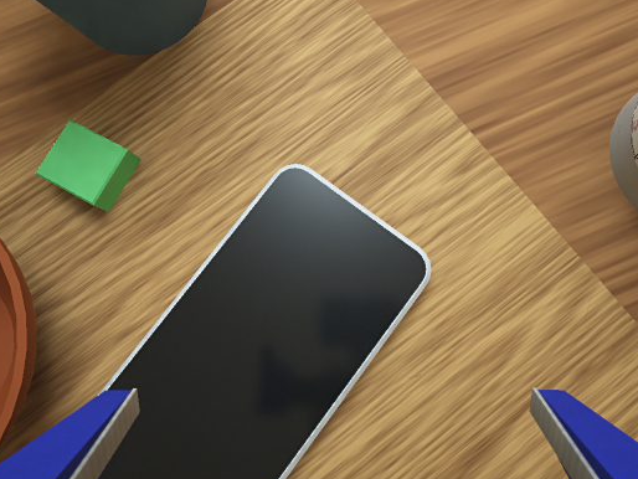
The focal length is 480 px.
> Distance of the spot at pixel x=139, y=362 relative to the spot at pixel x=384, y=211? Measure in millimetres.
104
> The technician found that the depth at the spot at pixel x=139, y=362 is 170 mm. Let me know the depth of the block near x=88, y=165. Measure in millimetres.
179
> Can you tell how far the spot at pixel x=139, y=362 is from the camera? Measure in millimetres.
170
